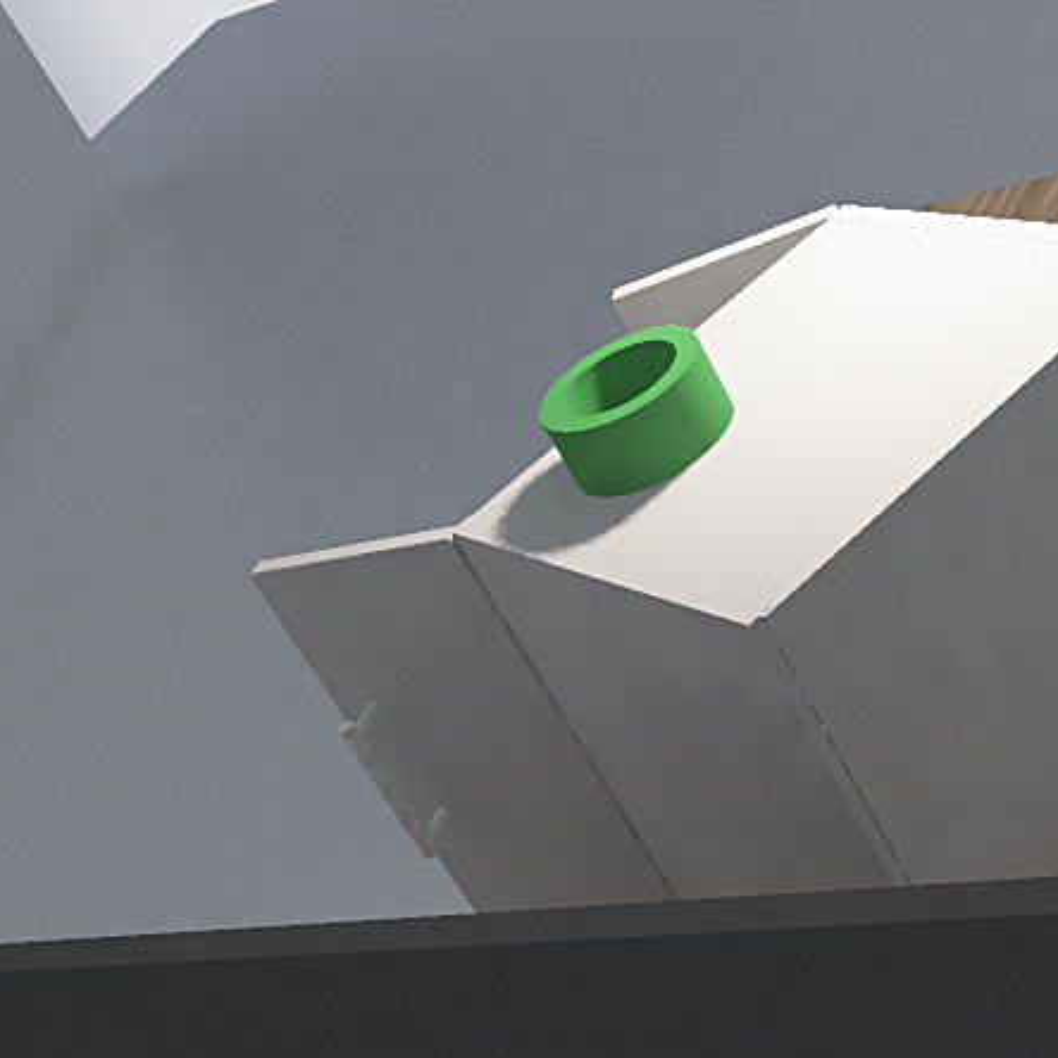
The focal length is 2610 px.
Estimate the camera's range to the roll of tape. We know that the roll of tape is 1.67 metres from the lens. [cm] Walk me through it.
Depth ≈ 167.0 cm (given)
So the depth is 167.0 cm.
